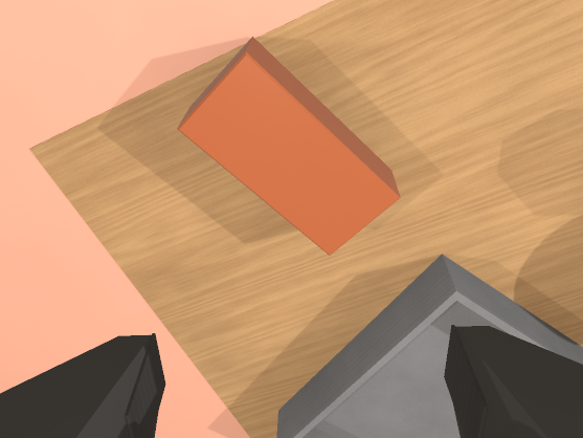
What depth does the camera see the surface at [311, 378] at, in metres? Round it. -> Approx. 0.31 m
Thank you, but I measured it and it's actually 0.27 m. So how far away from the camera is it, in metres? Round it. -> 0.27 m
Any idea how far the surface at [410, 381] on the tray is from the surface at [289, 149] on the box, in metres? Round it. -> Approx. 0.15 m
